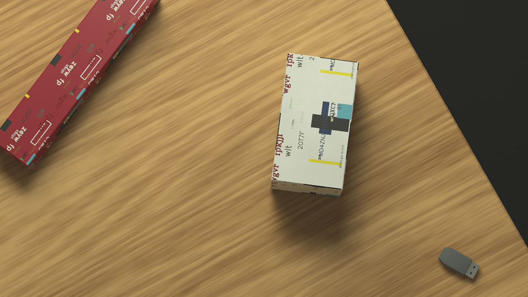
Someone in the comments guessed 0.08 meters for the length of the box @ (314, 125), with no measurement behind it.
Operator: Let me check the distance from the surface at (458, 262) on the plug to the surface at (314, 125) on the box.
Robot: About 0.19 meters
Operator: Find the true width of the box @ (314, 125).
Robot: About 0.06 meters
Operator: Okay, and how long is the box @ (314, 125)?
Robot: About 0.13 meters
